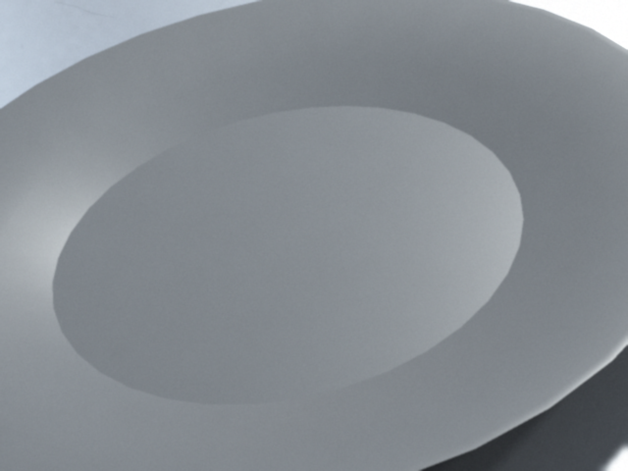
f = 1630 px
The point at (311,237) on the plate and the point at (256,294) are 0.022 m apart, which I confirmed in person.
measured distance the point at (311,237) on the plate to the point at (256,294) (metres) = 0.022
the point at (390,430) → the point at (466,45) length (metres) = 0.14
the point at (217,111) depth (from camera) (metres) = 0.426
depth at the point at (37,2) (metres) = 0.505
